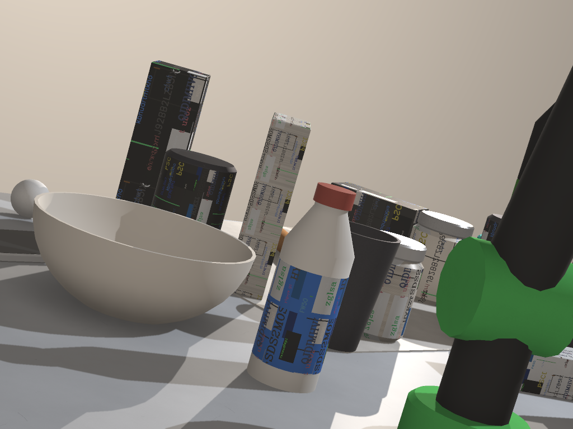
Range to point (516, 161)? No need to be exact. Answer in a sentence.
Point (516, 161) sits about 608cm away.
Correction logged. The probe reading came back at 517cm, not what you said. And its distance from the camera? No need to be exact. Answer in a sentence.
I'll go with the given 517cm.
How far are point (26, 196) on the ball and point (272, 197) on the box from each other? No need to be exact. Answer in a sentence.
It comes to 22cm.
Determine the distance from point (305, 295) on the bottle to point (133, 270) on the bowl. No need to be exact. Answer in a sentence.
I get 11cm.
